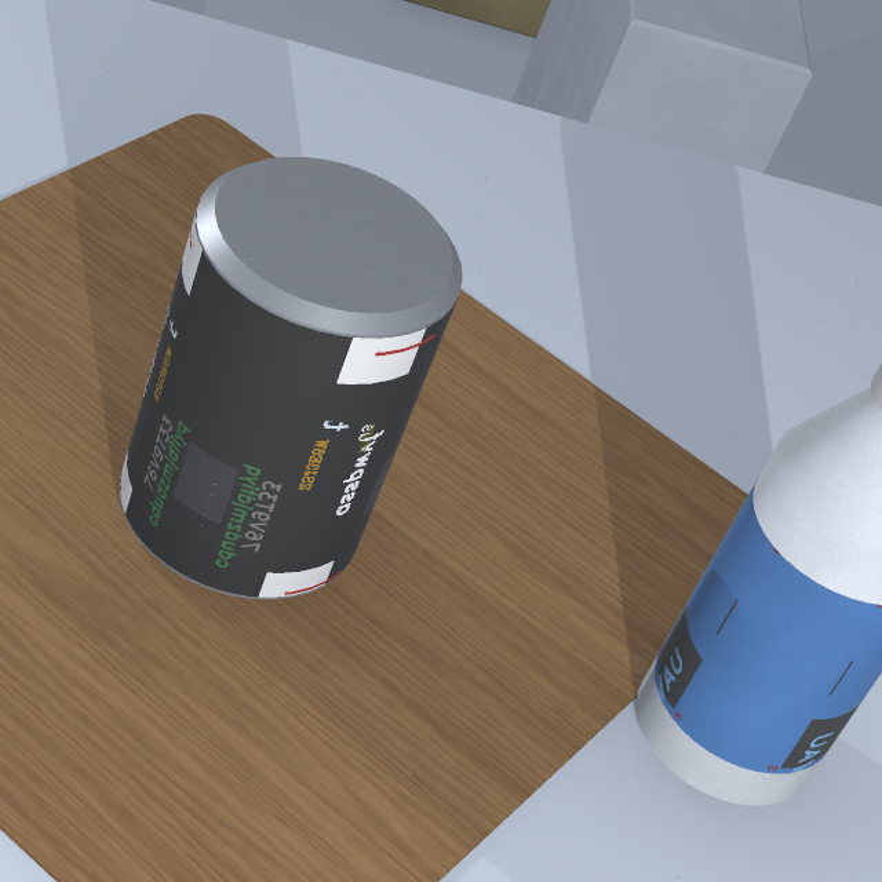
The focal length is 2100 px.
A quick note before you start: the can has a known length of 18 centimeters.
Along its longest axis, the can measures 18 centimeters.
